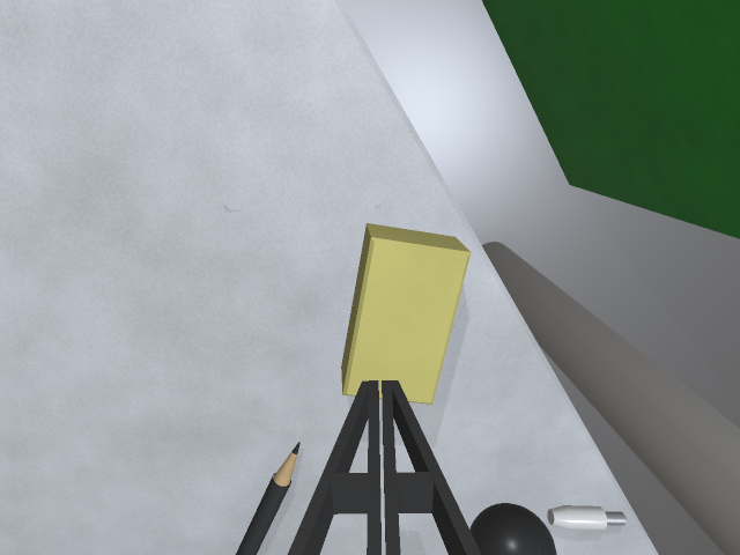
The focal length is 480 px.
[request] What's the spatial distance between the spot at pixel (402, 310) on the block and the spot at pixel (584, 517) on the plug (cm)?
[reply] approximately 13.6 centimetres
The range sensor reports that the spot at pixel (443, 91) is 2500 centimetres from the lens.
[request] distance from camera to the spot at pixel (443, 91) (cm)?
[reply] That 2500 centimetres doesn't fit this picture. I'd estimate 93.8 centimetres.
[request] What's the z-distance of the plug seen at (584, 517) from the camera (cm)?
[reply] approximately 20.6 centimetres
